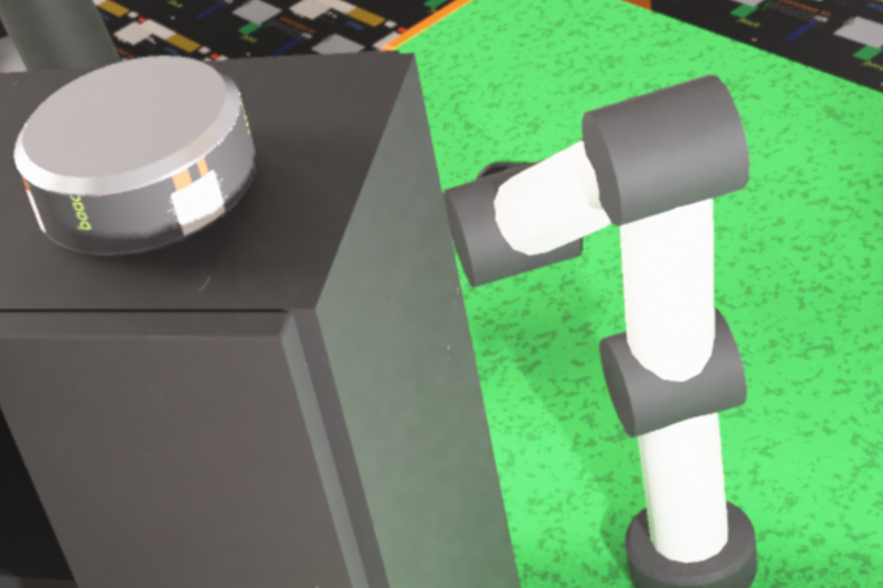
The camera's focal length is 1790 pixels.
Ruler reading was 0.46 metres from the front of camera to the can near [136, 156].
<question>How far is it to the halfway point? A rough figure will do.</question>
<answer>0.23 metres</answer>
